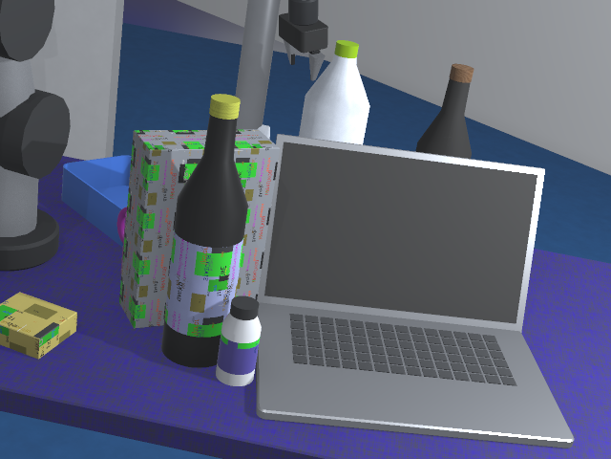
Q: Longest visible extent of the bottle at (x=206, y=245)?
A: approx. 30.6 cm
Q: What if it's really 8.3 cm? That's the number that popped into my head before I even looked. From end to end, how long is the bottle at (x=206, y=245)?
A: approx. 30.6 cm
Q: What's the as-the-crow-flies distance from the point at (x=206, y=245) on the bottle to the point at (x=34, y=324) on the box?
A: approx. 21.6 cm
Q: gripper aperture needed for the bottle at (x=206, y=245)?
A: approx. 7.3 cm
